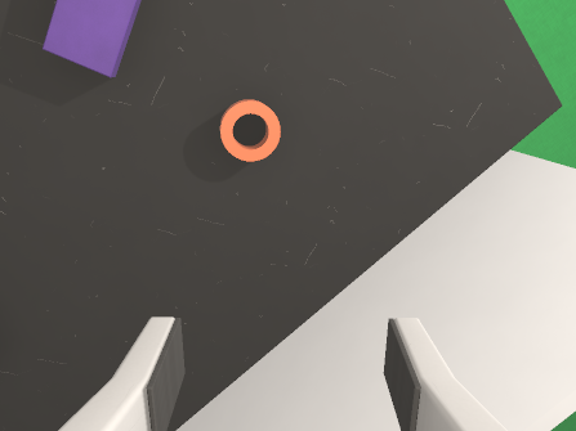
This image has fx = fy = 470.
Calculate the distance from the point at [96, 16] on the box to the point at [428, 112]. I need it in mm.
roughly 305 millimetres
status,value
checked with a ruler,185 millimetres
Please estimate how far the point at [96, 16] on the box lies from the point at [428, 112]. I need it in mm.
185 millimetres
